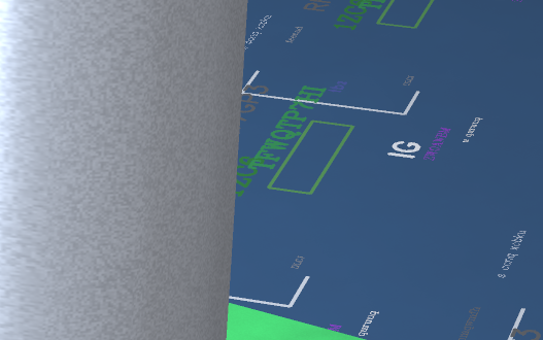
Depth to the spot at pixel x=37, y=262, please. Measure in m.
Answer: 0.446 m
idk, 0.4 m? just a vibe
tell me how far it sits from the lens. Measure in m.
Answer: 0.446 m
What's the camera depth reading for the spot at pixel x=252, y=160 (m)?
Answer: 1.222 m
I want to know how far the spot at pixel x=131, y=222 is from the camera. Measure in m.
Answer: 0.448 m
